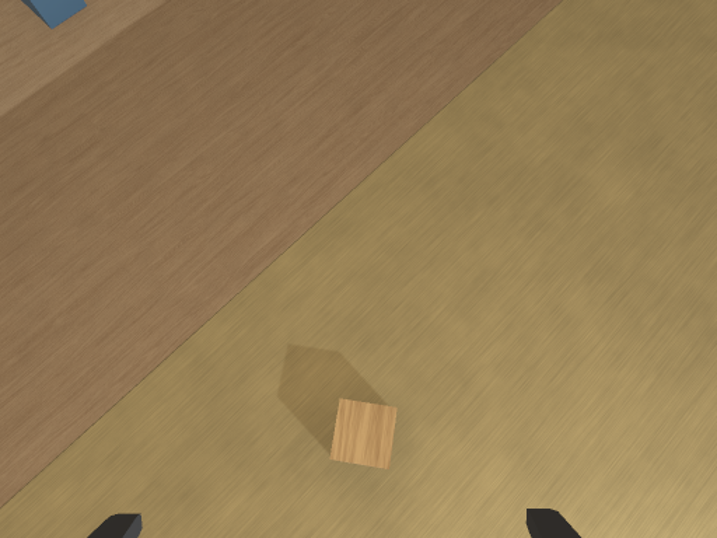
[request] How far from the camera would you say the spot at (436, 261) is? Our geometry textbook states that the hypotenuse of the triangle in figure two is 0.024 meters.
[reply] About 0.476 meters from the camera.
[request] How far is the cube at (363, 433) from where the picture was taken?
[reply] About 0.381 meters.
